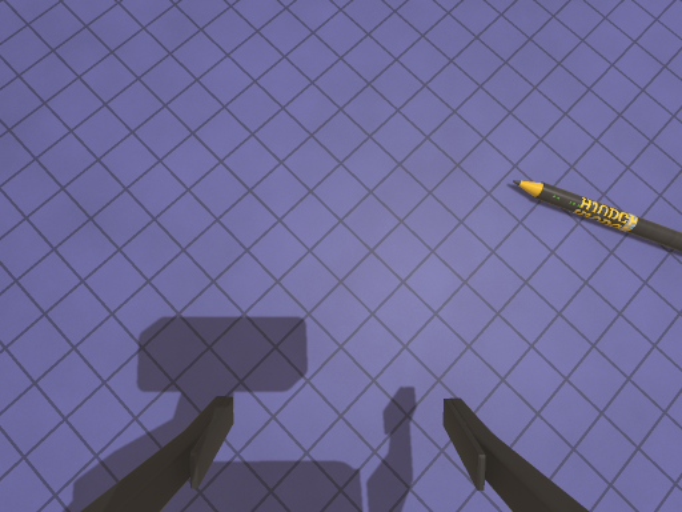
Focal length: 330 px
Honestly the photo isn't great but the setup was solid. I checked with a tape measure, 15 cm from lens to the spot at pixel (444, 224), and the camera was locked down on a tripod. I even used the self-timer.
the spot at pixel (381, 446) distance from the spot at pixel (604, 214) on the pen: 14 cm.
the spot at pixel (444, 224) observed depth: 15 cm.
